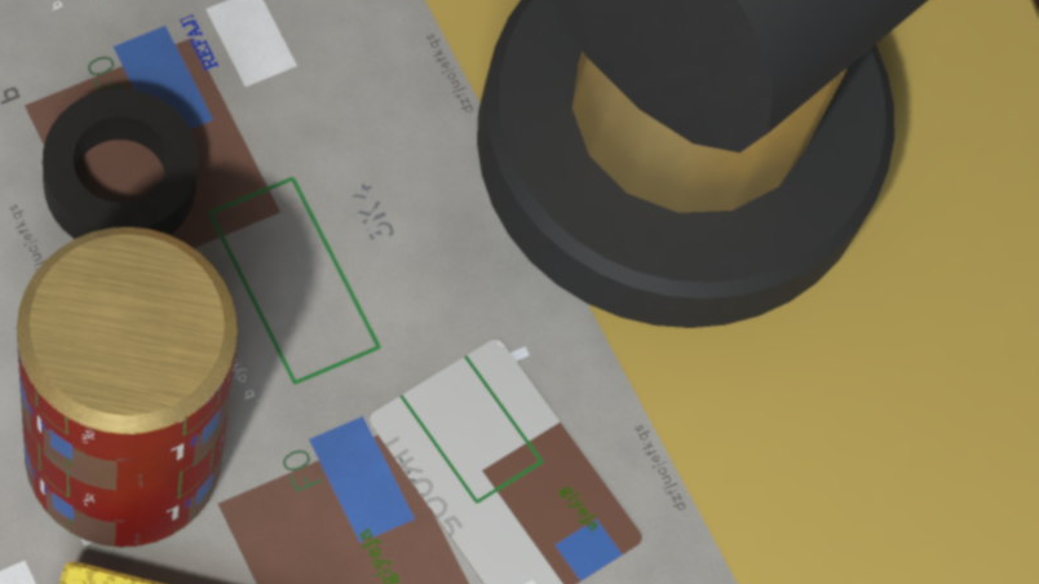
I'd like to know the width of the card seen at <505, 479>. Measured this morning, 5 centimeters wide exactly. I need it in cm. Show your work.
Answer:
Actual size = 5.0 cm (given)
So the width is 5.0 cm.
